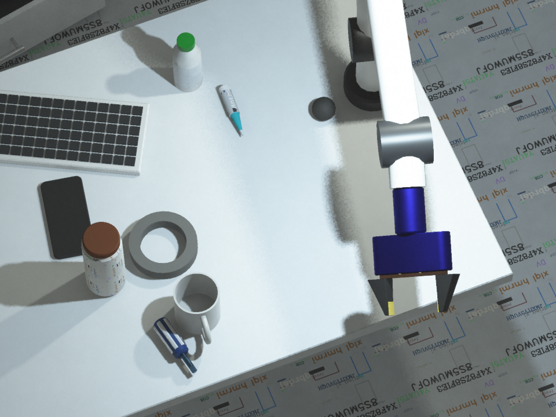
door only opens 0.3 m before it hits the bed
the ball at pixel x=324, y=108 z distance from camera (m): 4.9
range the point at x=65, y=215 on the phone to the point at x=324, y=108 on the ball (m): 0.5
